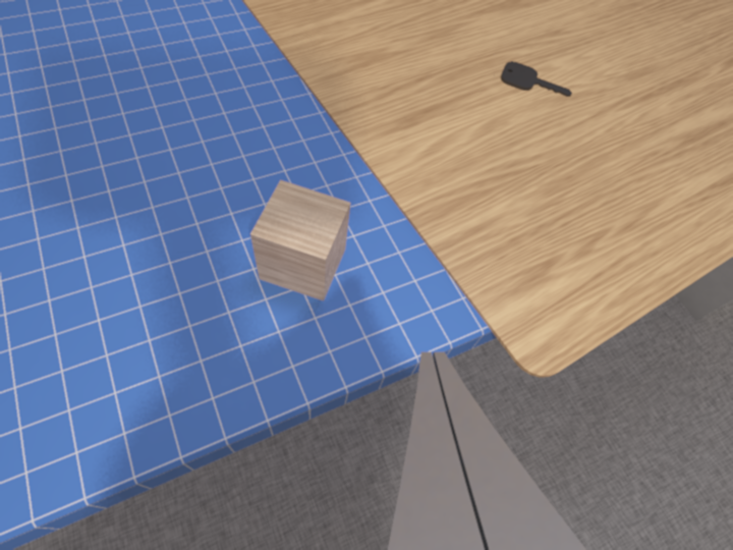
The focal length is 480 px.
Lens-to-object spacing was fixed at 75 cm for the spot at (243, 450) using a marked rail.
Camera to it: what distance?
75 cm
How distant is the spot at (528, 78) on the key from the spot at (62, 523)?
approx. 36.9 cm
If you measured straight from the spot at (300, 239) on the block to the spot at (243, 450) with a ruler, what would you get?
approx. 63 cm
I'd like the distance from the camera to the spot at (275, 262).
approx. 22.8 cm
